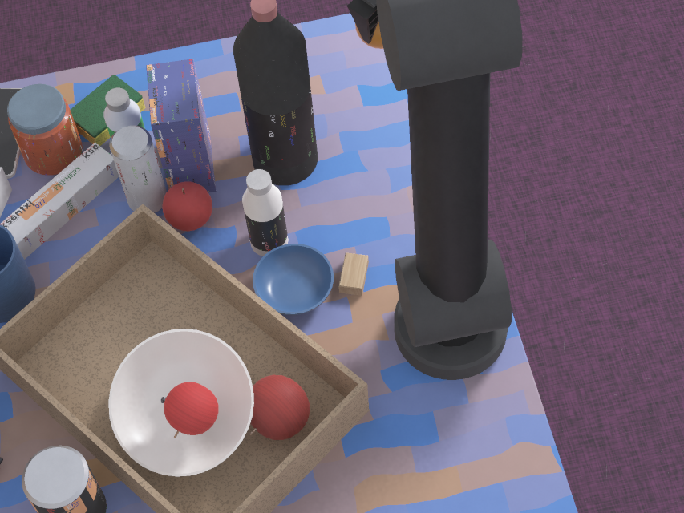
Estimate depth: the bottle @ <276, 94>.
1.64 m

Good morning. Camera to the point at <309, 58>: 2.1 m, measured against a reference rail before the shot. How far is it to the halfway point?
1.05 m

